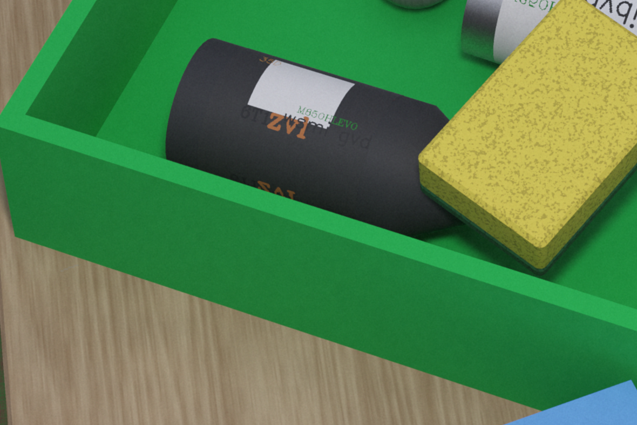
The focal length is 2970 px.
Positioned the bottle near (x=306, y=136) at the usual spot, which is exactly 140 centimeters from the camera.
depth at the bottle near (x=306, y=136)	140 centimeters
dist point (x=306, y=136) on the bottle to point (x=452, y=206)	7.9 centimeters
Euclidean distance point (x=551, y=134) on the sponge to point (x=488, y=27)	11.3 centimeters
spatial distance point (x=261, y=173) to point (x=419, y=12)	16.3 centimeters
